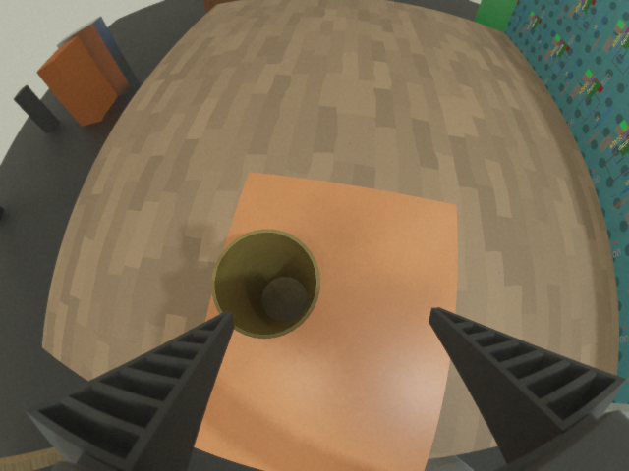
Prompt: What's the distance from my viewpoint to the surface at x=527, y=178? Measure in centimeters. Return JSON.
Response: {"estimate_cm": 35.1}

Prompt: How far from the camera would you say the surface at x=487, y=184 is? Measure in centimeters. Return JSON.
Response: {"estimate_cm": 34.6}

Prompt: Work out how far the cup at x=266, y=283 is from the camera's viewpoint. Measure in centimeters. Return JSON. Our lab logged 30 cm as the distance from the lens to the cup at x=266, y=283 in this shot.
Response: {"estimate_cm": 30}

